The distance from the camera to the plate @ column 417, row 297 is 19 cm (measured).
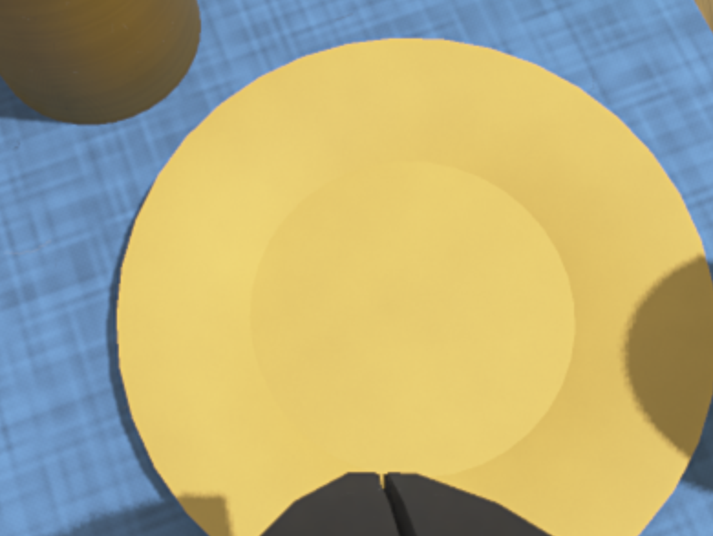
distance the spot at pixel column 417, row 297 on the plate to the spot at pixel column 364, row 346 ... 1.7 cm
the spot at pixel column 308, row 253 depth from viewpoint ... 19.2 cm
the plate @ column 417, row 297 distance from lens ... 19 cm
